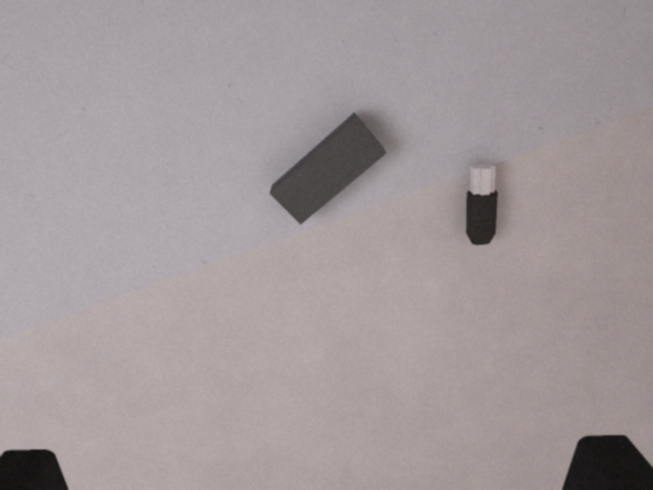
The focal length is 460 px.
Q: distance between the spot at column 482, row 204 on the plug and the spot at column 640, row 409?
Approx. 0.222 m

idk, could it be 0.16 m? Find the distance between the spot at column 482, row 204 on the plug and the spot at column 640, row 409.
Approx. 0.222 m

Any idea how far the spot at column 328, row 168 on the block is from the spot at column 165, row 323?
Approx. 0.152 m

